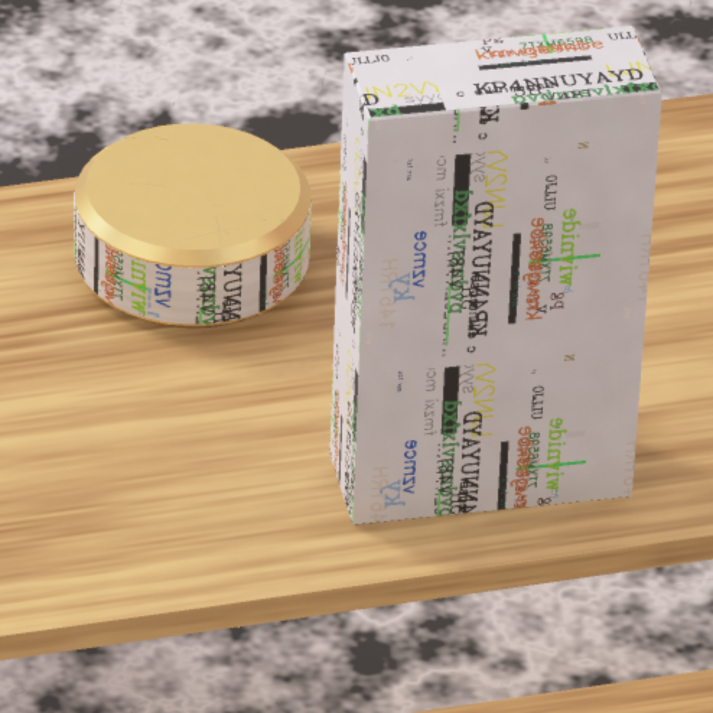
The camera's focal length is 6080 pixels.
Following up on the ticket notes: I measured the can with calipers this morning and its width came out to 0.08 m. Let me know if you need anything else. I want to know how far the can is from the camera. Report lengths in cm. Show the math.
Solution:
True size: about 8.0 cm, as given
Opposite edges: (74, 225), (309, 225)
Apparent size = 309 - 74 = 235 px
Depth = focal length * true size / apparent size = 6080 * 8.0 / 235 = 207.0 cm
